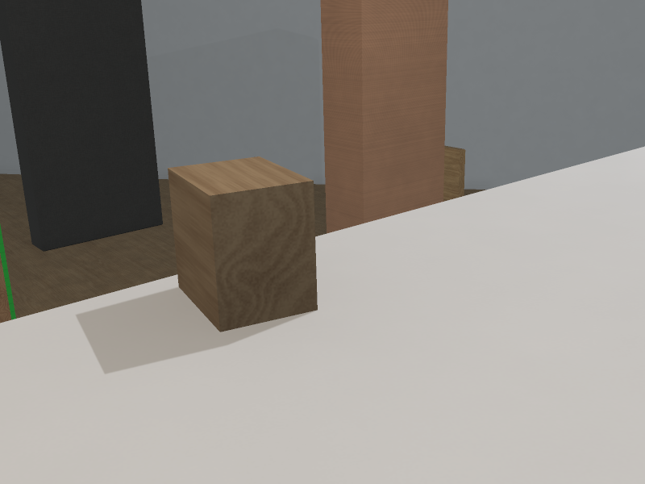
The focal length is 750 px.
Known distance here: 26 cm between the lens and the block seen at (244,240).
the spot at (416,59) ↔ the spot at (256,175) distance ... 160 cm.
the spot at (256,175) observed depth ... 28 cm.
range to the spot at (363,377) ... 23 cm.
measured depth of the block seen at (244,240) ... 26 cm.
